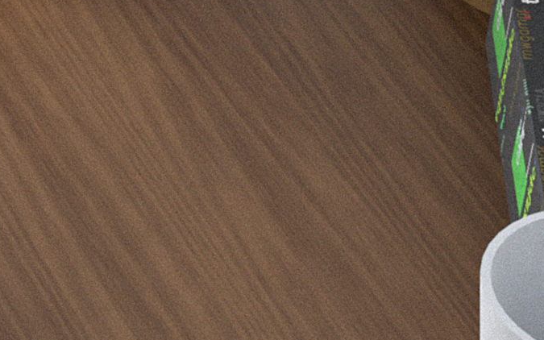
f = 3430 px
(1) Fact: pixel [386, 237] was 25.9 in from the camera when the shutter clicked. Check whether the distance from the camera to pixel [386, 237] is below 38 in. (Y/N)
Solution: Y
